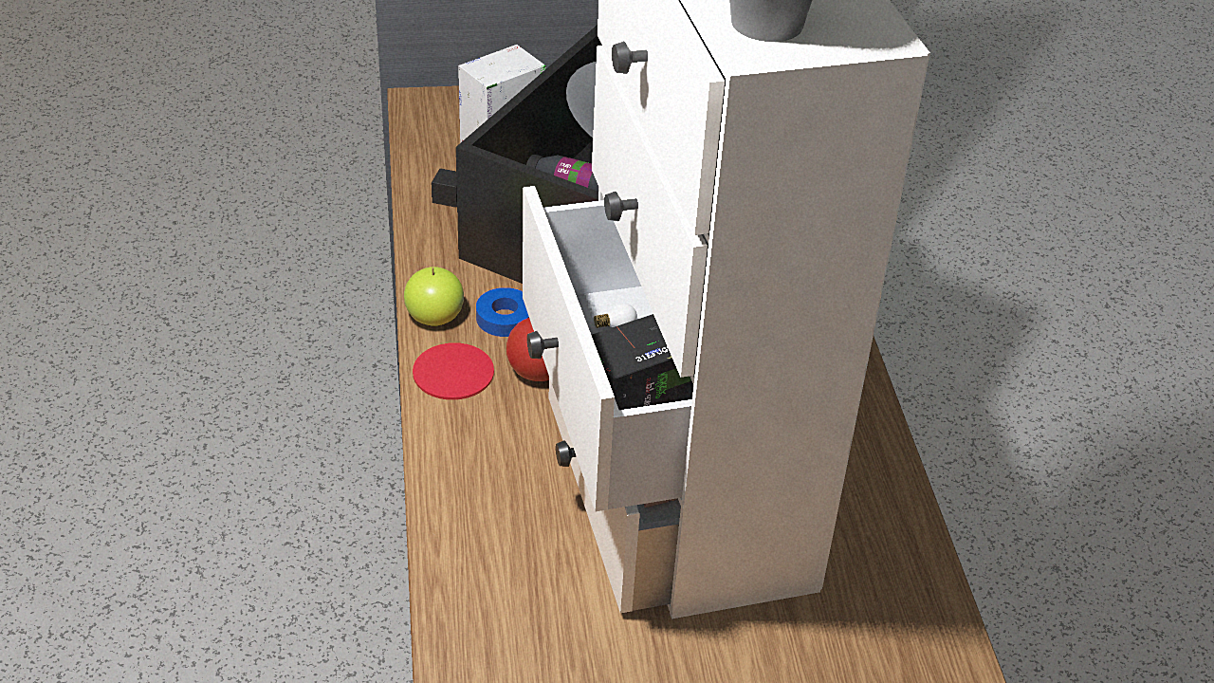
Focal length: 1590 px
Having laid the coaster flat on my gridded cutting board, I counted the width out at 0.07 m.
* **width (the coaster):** 0.07 m
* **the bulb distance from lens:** 1.23 m
